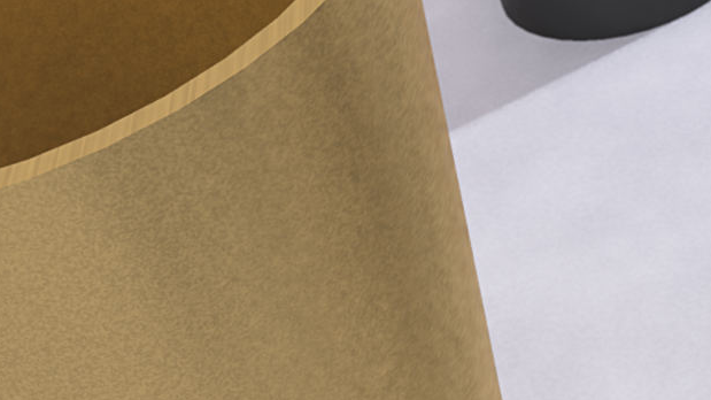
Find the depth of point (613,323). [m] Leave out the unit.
0.269
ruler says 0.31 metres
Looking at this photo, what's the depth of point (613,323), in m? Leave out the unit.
0.31
